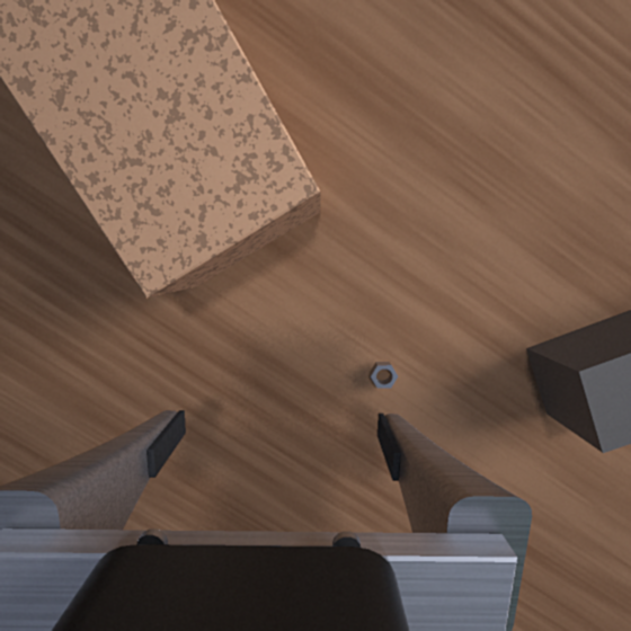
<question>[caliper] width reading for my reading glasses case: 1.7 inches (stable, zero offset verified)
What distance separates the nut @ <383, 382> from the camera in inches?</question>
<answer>7.3 inches</answer>
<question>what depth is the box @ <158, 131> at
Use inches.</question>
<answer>4.6 inches</answer>
